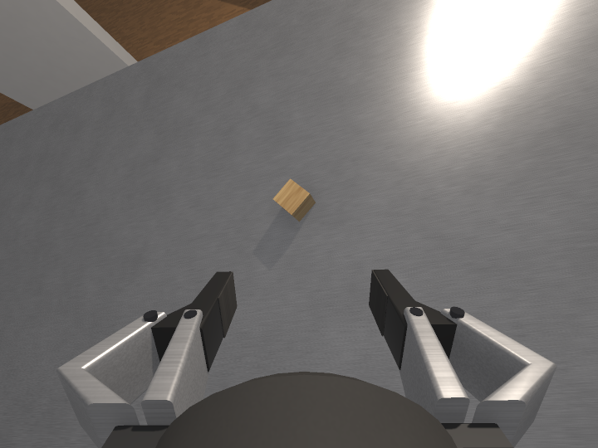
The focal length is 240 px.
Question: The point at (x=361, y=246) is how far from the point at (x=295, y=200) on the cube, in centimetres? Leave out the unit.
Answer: 10.5

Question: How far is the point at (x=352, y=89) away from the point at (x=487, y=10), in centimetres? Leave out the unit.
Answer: 21

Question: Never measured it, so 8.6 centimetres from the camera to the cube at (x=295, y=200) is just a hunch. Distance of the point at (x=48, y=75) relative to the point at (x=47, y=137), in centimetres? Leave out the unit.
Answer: 145.3

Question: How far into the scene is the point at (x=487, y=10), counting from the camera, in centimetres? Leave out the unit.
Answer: 34.1

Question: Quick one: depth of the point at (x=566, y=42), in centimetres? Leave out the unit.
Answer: 30.1

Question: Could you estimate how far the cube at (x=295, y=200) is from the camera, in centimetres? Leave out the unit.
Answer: 31.3

